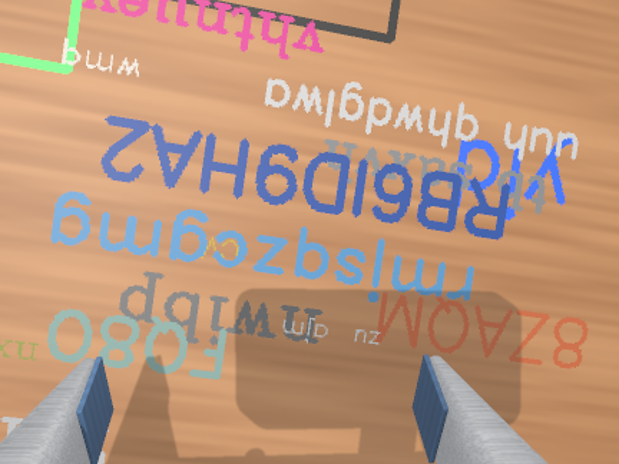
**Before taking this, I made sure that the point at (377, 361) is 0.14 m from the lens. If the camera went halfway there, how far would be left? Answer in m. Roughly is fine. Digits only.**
0.07

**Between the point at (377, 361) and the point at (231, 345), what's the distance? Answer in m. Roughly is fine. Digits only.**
0.04

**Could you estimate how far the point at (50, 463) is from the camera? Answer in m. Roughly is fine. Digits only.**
0.08

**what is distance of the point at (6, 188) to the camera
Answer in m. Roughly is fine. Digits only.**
0.13

